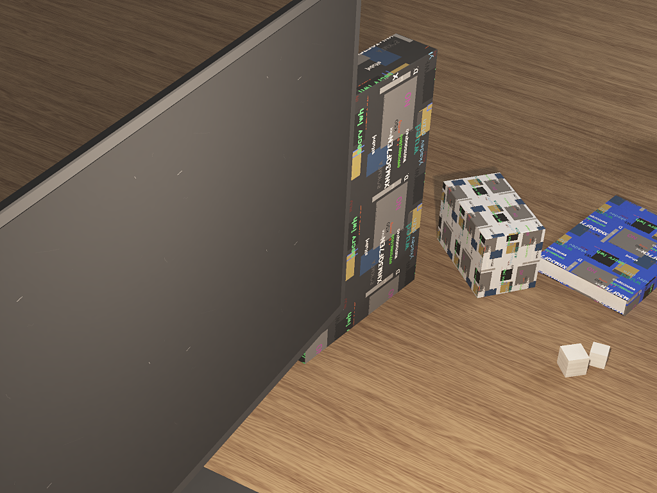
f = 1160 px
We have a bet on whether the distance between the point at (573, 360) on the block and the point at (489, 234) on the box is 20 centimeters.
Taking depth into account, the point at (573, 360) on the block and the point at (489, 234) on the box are 16 centimeters apart.
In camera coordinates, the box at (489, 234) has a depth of 125 centimeters.
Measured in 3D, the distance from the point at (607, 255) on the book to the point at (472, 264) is 17 centimeters.
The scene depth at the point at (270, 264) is 94 centimeters.
